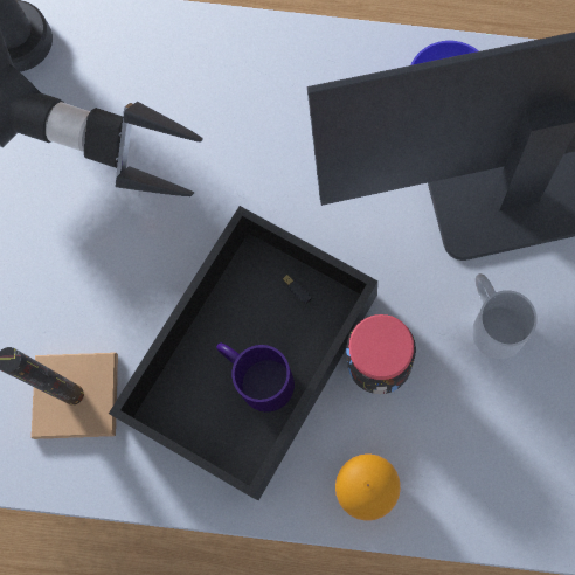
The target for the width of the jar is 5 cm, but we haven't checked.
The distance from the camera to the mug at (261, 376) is 130 cm.
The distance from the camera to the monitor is 110 cm.
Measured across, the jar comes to 8 cm.
